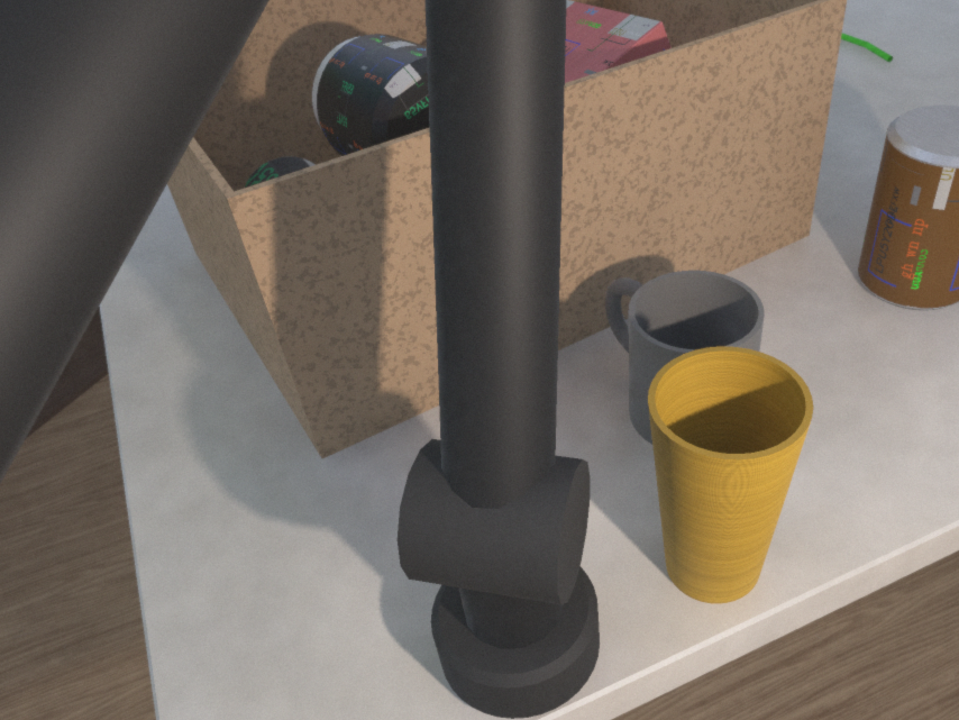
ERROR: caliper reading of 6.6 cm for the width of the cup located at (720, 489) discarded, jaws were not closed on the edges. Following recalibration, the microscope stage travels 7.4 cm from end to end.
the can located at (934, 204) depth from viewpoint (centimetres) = 52.1
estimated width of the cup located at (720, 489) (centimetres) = 5.9
